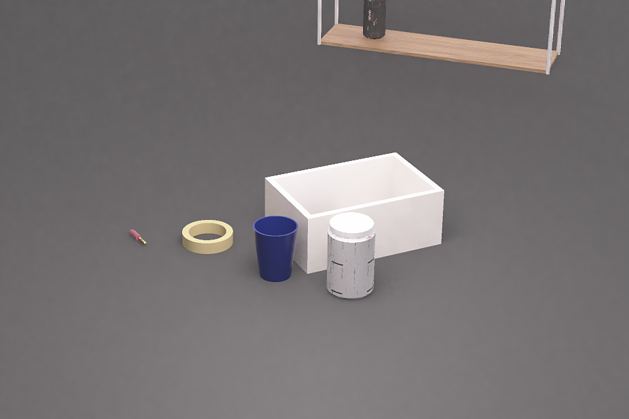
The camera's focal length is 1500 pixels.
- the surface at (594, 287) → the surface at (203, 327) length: 76 centimeters
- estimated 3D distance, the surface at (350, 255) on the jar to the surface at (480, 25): 160 centimeters
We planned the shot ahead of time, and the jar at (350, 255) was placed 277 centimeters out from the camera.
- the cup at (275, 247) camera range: 283 centimeters
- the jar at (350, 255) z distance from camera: 277 centimeters
